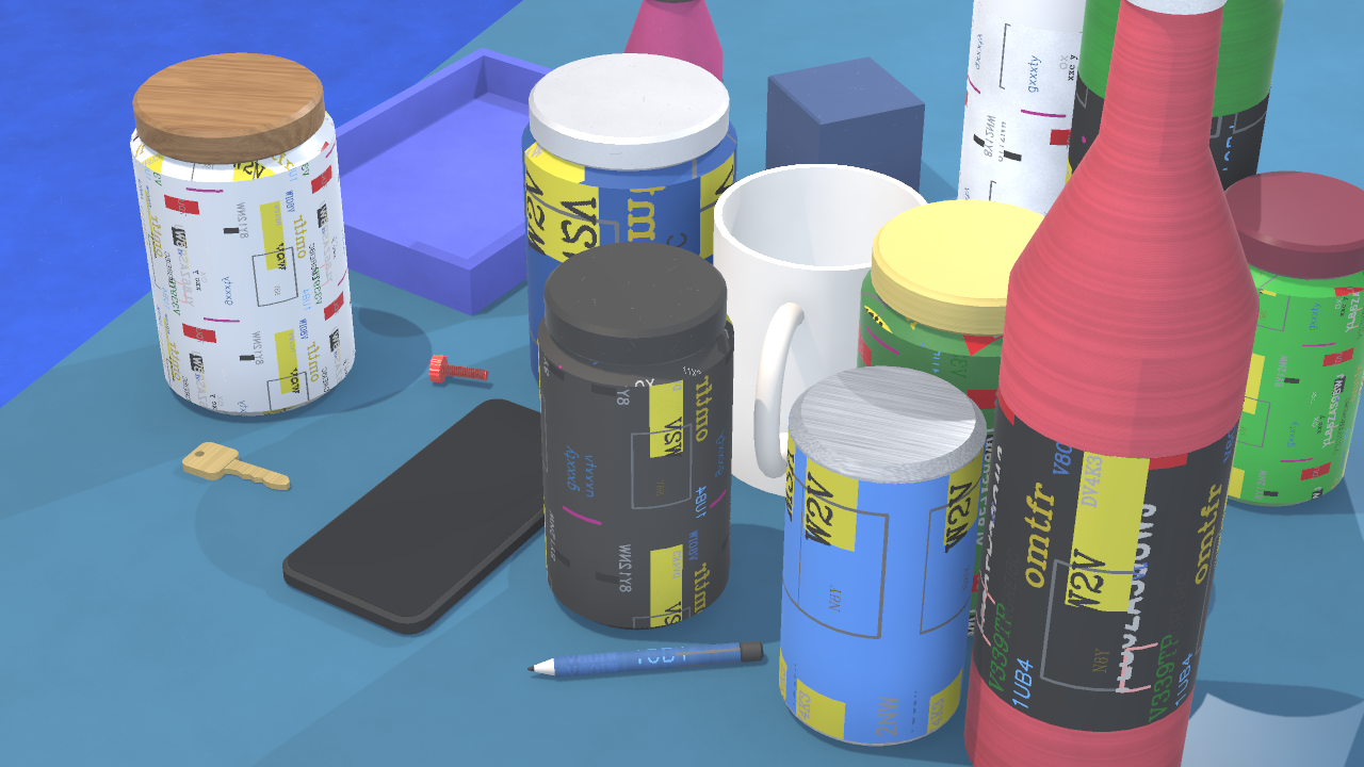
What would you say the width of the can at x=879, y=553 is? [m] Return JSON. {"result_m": 0.065}
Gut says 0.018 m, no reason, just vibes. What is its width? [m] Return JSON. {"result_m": 0.065}
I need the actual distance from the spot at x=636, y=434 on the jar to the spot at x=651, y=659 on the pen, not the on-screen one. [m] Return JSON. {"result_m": 0.09}
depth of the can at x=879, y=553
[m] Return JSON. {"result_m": 0.727}
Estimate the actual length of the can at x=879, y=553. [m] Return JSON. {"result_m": 0.133}
